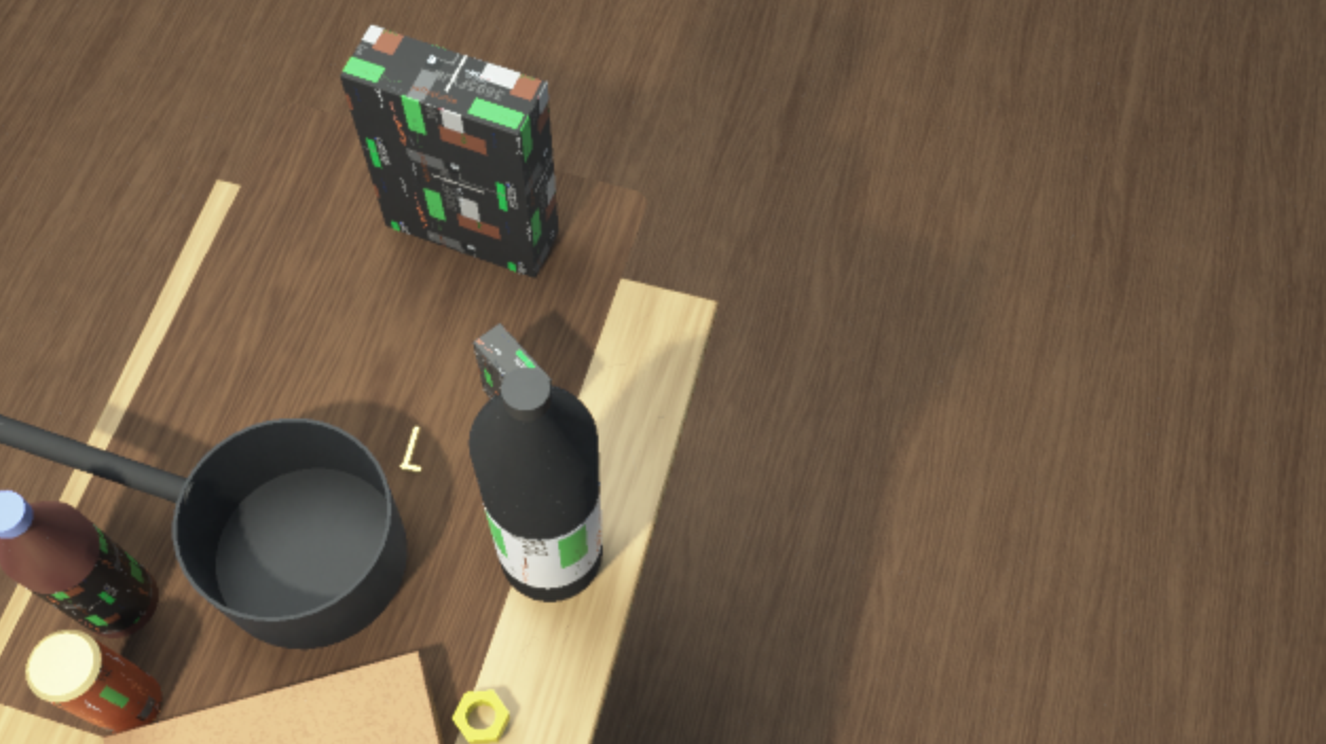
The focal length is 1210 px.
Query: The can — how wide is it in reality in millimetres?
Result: 53 mm.
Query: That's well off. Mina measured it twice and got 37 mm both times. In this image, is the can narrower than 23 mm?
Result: No.
